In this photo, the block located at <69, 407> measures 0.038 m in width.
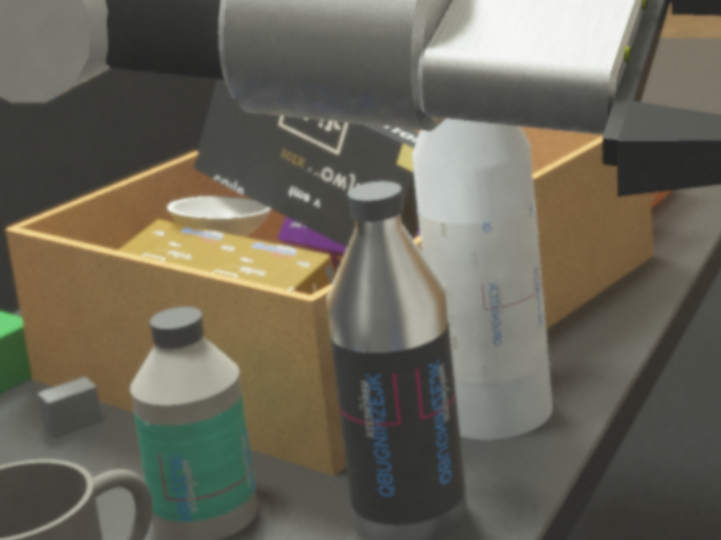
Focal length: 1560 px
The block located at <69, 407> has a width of 0.038 m.
